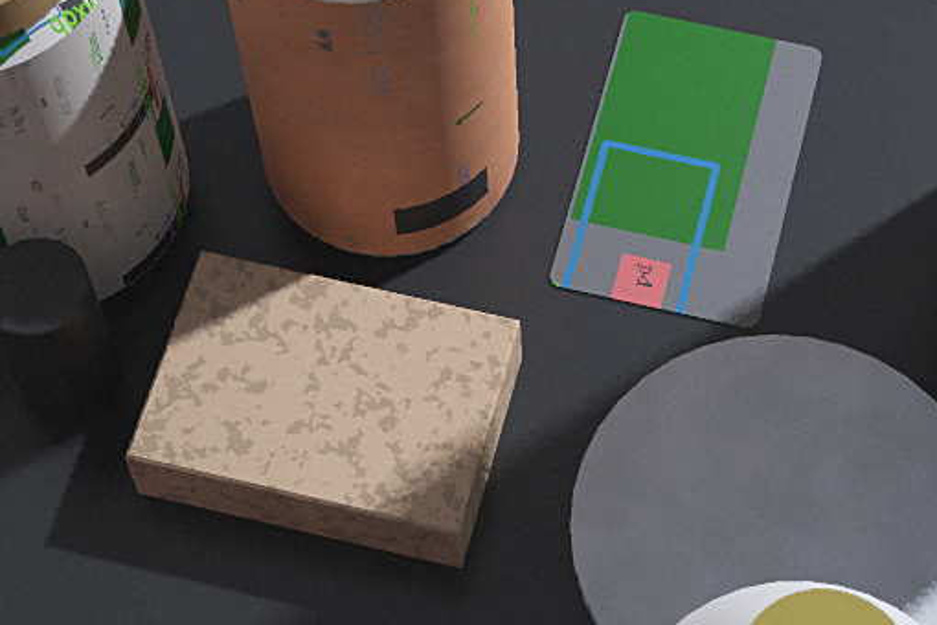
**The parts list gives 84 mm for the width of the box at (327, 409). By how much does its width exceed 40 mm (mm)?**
44 mm

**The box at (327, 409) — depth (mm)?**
605 mm

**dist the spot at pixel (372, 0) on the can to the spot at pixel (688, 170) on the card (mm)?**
143 mm

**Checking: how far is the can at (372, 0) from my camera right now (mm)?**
547 mm

